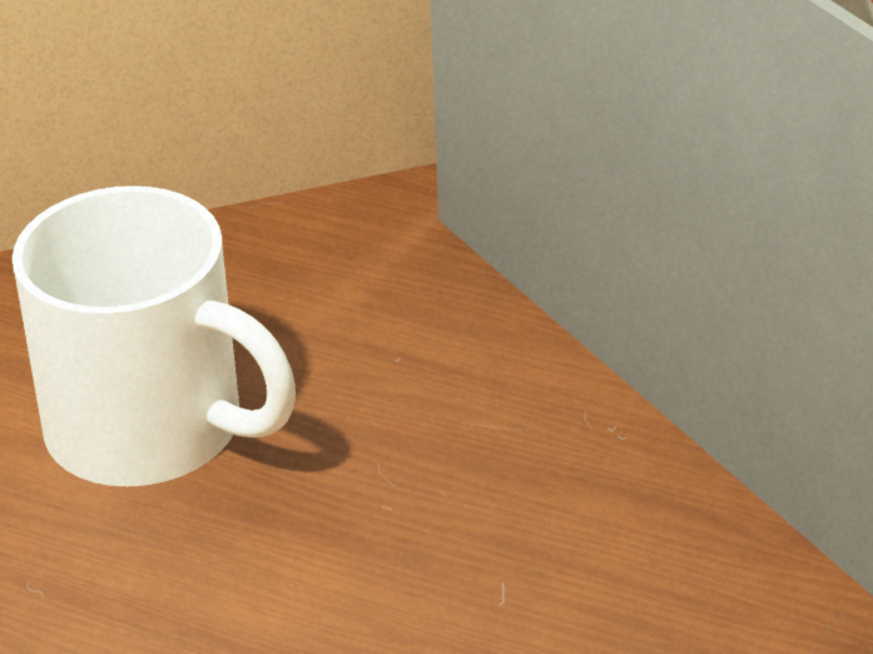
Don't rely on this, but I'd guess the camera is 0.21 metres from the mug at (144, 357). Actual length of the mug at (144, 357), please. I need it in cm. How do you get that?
Distance from the camera ≈ 86.3 cm
Edges: (70, 198), (197, 468)
Span in the image = √((197 - 70)² + (468 - 198)²) = 298 px
Focal length ≈ 2330 px
Physical span = distance from the camera · span in the image / focal length = 86.3 · 298 / 2330 = 11.0 cm
